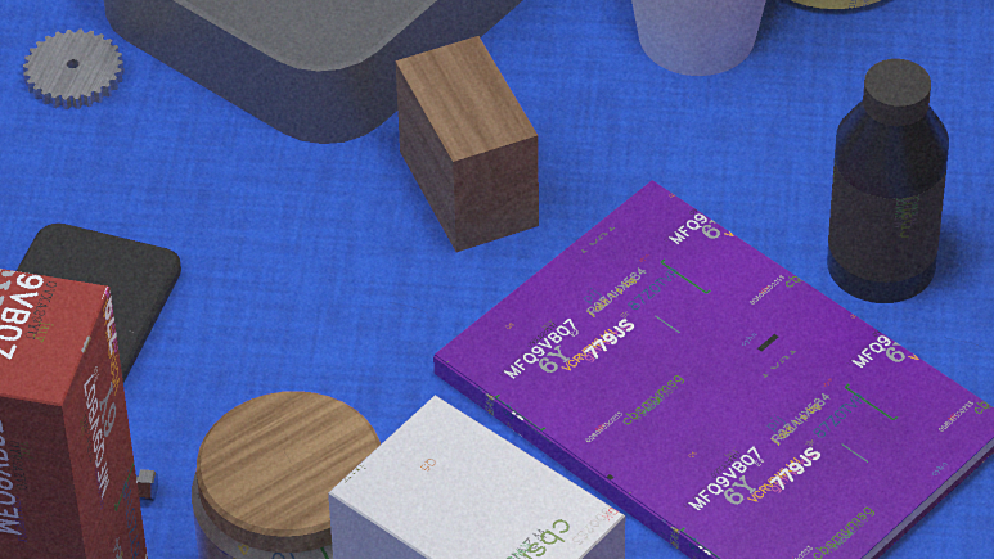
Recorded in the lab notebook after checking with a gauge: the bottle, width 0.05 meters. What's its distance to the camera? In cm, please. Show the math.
True size ≈ 5.0 cm (your figure)
Edges: (834, 176), (944, 185)
Size in pixels = √((944 - 834)² + (185 - 176)²) = 110 px
Focal length ≈ 3730 px
Depth = focal length × true size / size in pixels = 3730 × 5.0 / 110 = 169.5 cm
